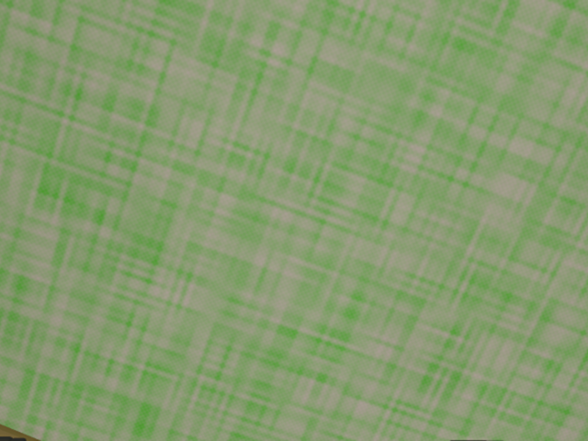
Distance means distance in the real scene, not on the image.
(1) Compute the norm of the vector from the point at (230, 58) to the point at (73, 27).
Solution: Roughly 2.6 cm.
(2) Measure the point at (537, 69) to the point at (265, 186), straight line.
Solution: Around 5 cm, point to point.
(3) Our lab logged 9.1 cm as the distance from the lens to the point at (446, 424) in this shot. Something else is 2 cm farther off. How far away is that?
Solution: It works out to 11.1 cm.
